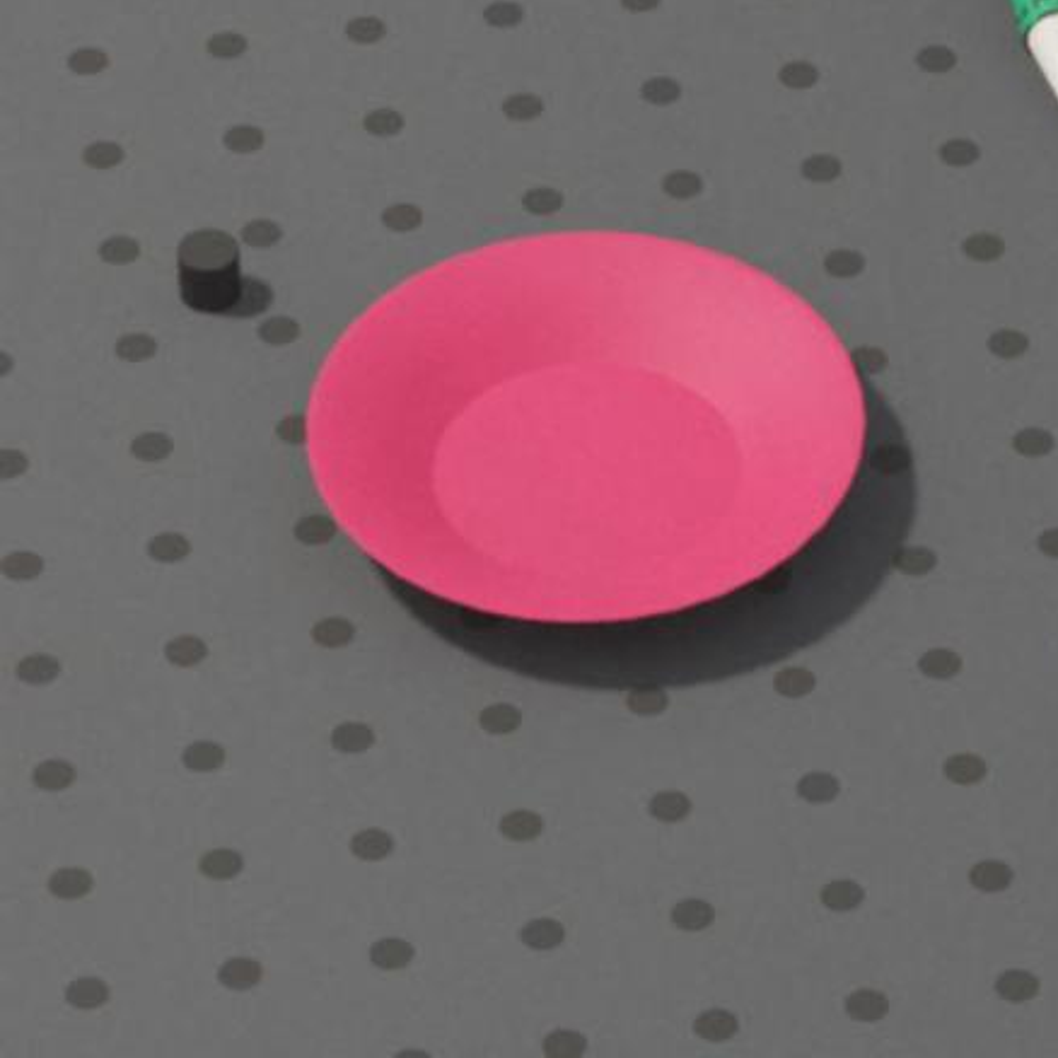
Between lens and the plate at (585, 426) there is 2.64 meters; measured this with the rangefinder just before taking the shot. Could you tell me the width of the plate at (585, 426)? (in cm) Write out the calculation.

Depth = 264.0 cm (as stated)
Edges: (307, 426), (863, 426)
Size in the image = 863 − 307 = 556 px
Focal length ≈ 10310 px
Physical size = depth × size in the image ÷ focal length = 264.0 × 556 ÷ 10310 = 14.2 cm
